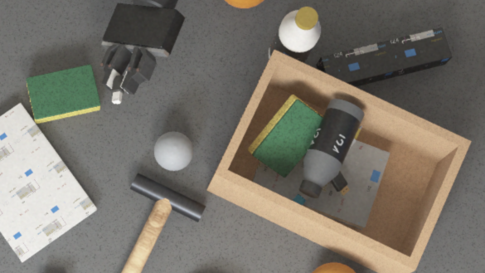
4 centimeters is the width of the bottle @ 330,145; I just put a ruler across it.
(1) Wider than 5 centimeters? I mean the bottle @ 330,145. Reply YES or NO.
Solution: NO
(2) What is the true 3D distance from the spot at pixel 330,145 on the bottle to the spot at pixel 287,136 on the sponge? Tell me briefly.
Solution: 6 centimeters
